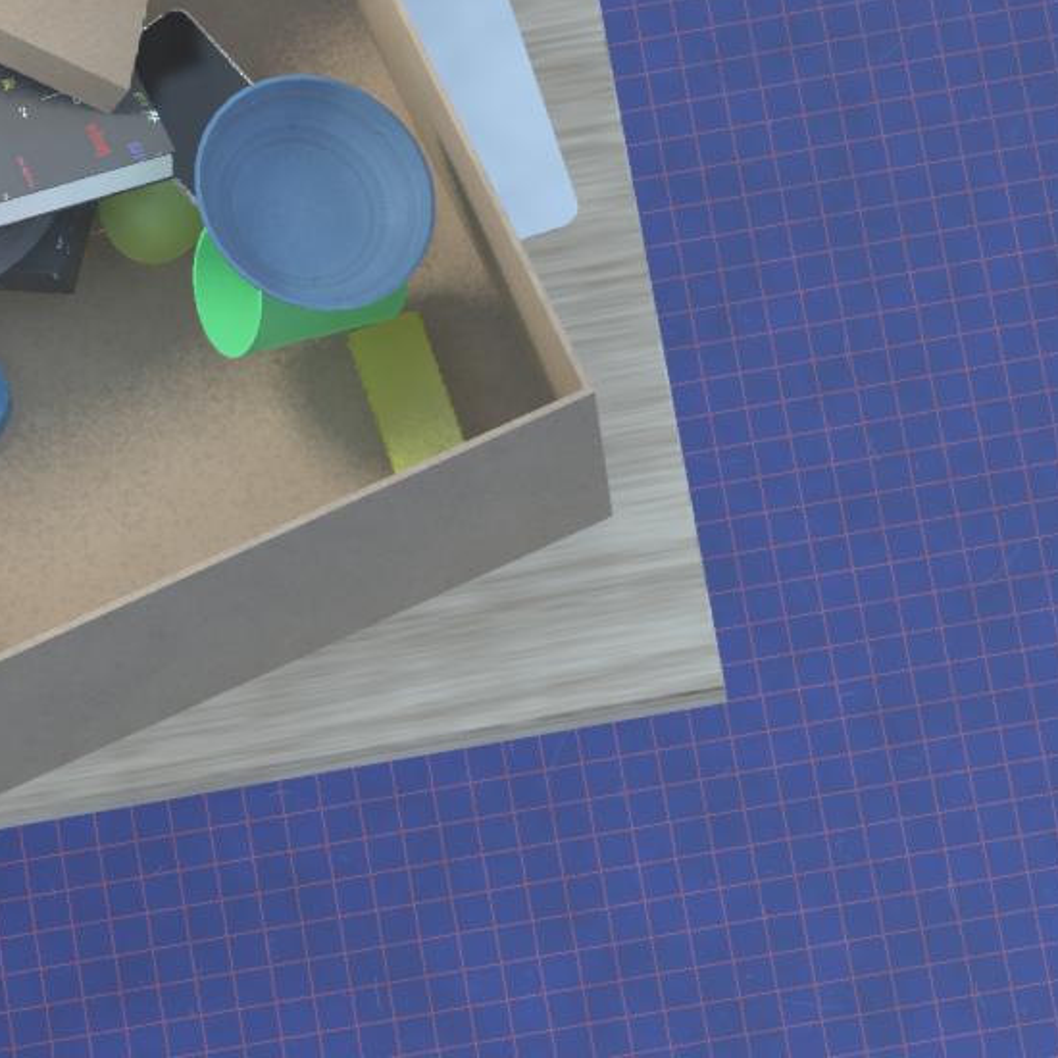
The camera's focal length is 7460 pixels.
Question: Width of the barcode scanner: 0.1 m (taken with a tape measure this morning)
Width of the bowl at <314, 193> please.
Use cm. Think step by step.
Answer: Distance: about 421.5 cm
Opposite edges: (197, 192), (433, 192)
Size in pixels = 433 - 197 = 236 px
Actual size = distance * size in pixels / focal length = 421.5 * 236 / 7460 = 13.3 cm
